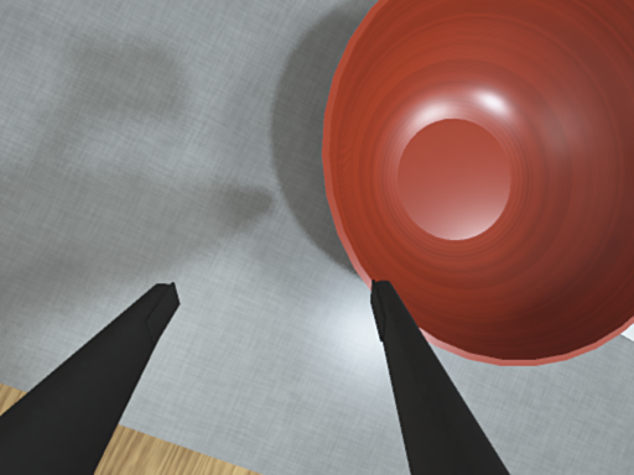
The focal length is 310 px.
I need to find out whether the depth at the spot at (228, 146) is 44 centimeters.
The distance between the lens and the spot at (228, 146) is 19 centimeters.
